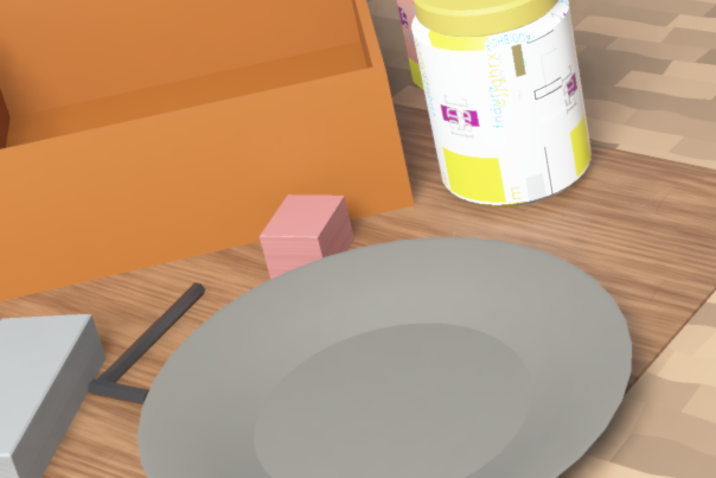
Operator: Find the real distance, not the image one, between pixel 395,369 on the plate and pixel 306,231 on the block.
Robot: Approx. 10.3 centimeters
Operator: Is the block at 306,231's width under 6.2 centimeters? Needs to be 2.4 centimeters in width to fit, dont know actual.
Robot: Yes
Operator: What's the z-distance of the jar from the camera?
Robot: Approx. 84.9 centimeters
